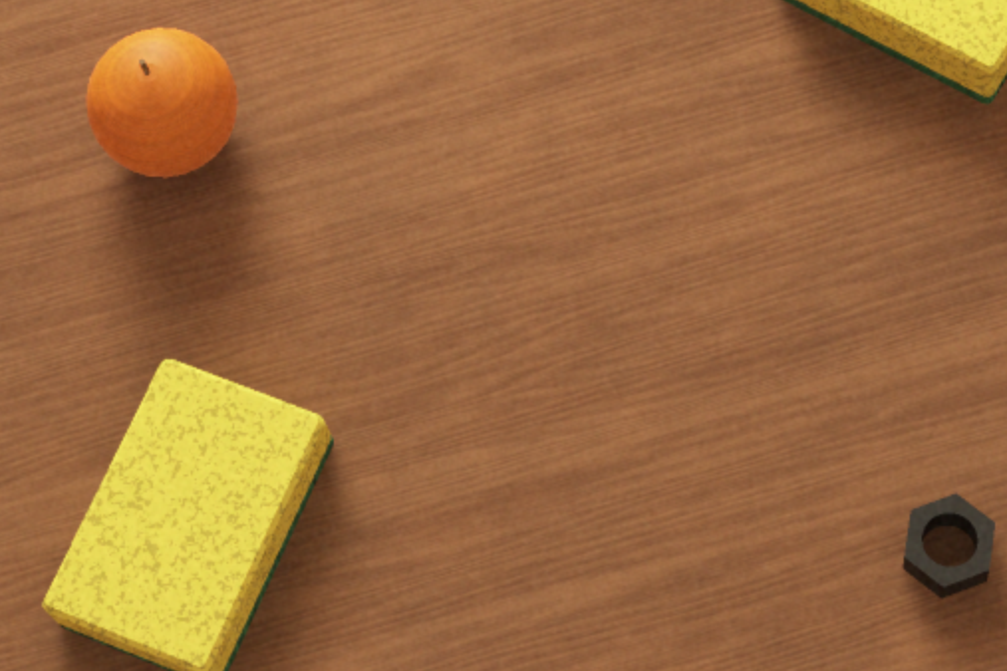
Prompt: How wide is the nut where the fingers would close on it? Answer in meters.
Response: 0.031 metres

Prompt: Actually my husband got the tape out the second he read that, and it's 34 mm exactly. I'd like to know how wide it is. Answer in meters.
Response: 0.034 metres

